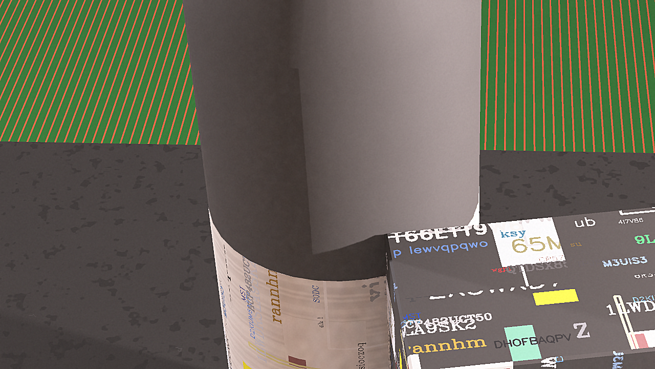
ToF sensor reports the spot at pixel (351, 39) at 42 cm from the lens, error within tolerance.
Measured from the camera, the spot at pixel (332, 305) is 47.5 cm away.
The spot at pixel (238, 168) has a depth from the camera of 45.7 cm.
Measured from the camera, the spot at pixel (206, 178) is 48.6 cm away.
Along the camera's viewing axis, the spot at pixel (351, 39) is 42 cm out.
